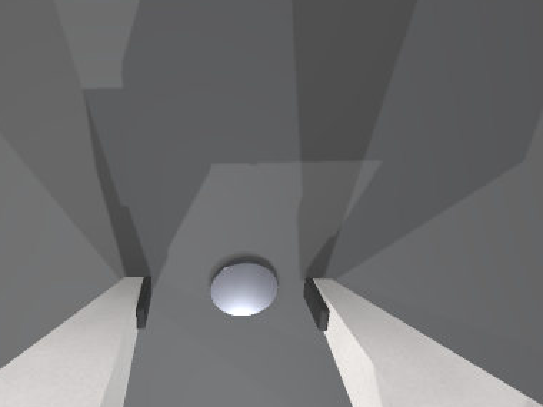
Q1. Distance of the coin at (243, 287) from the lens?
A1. Along the camera's viewing axis, the coin at (243, 287) is 12.1 centimetres out.

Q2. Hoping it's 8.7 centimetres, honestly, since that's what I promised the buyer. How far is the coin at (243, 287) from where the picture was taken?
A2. The camera sees the coin at (243, 287) at a depth of 12.1 centimetres.

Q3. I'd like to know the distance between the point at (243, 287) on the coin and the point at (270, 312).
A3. Measured point to point, the point at (243, 287) on the coin and the point at (270, 312) are 1.6 centimetres apart.

